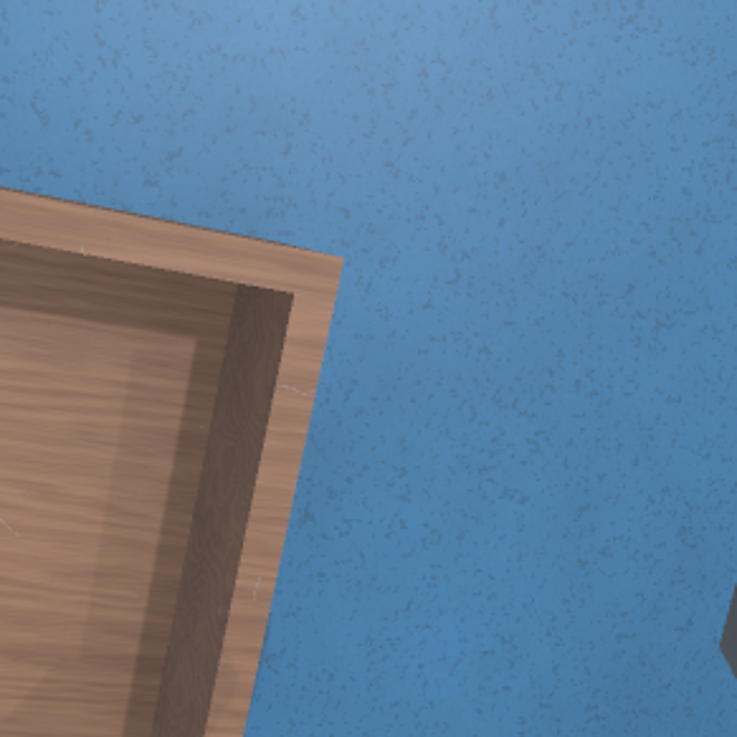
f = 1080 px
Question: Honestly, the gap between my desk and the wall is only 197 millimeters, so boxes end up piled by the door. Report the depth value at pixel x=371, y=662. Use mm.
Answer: The range from the camera to pixel x=371, y=662 is 226 millimeters.

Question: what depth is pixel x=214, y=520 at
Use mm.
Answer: Relative to the camera, pixel x=214, y=520 sits at a depth of 189 millimeters.

